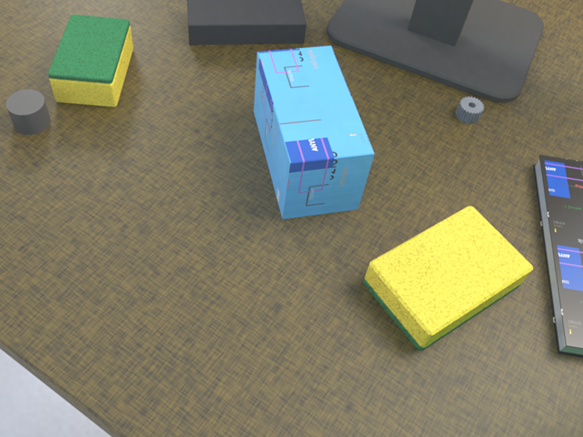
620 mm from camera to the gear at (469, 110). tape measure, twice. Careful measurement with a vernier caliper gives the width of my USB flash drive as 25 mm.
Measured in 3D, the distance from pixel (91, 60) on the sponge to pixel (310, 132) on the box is 234 mm.
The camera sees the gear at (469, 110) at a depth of 620 mm.
